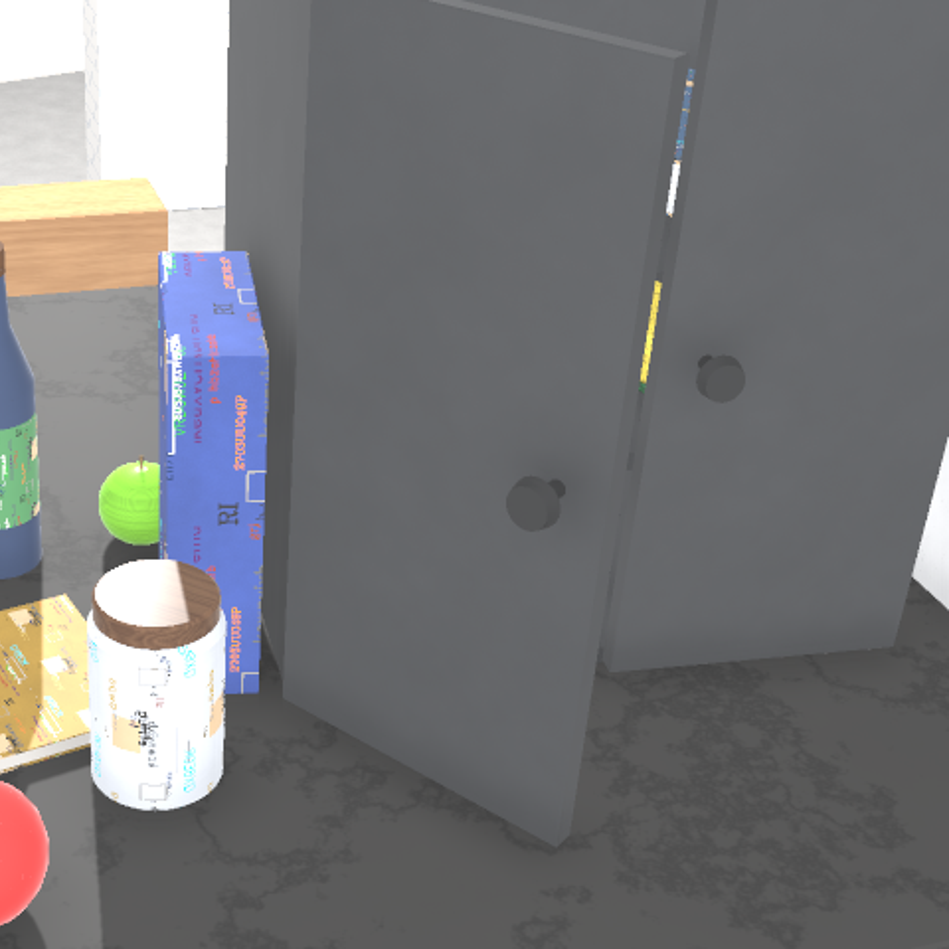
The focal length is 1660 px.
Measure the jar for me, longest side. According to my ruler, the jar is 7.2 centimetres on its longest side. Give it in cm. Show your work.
Real size = 7.2 cm (given)
So the length is 7.2 cm.
